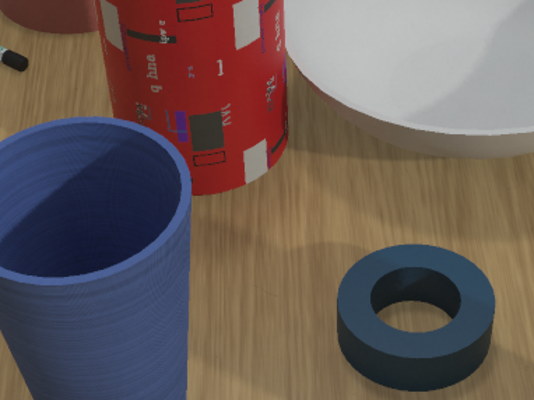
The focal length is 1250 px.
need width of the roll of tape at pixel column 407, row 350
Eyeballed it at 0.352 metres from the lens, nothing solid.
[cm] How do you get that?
Distance from the camera ≈ 44.8 cm
Edges: (337, 317), (492, 317)
Apparent size = 492 − 337 = 155 px
Physical size = distance from the camera × apparent size ÷ focal length = 44.8 × 155 ÷ 1250 = 5.6 cm
